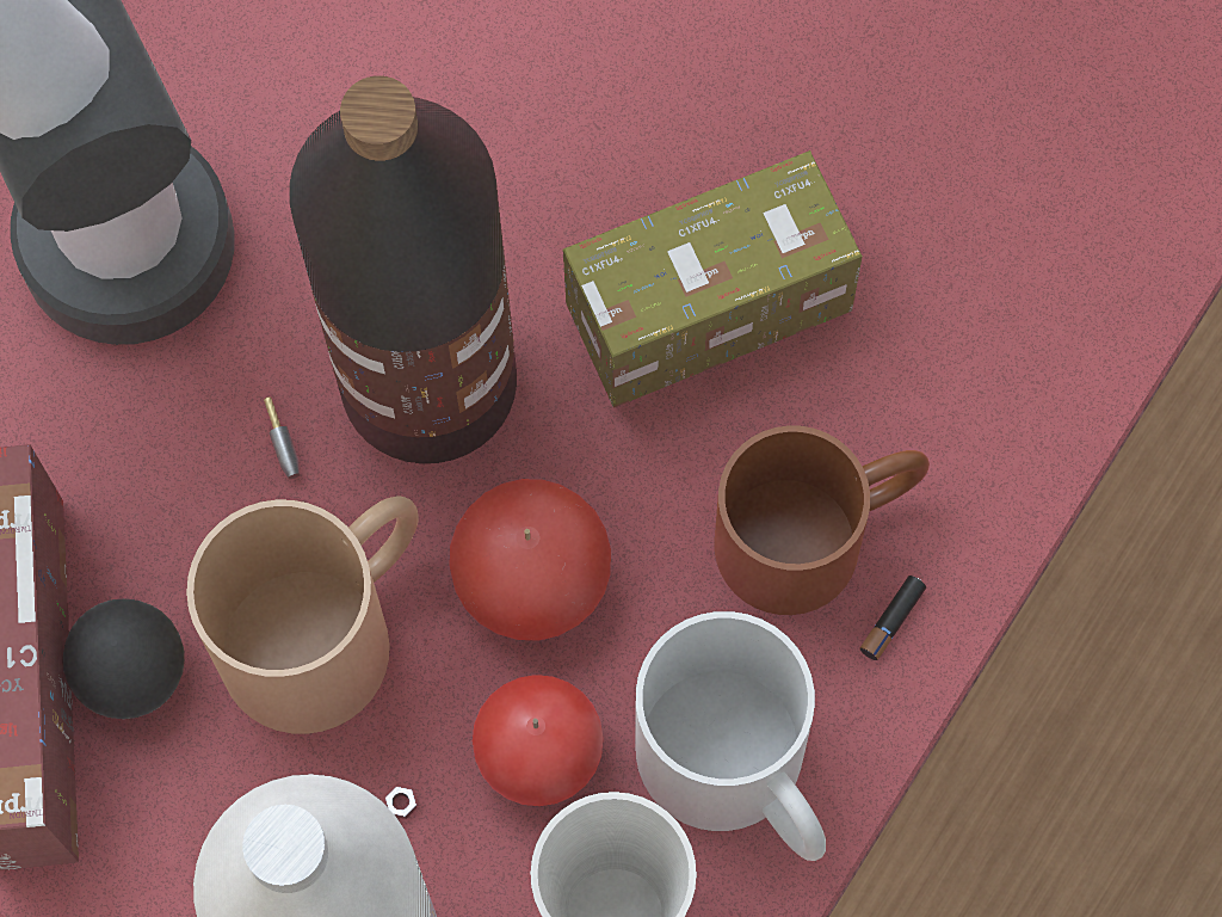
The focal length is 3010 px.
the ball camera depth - 139 centimeters
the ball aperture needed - 6 centimeters
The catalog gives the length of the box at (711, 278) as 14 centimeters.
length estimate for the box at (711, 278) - 14 centimeters
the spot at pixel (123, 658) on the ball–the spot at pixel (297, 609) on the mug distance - 10 centimeters
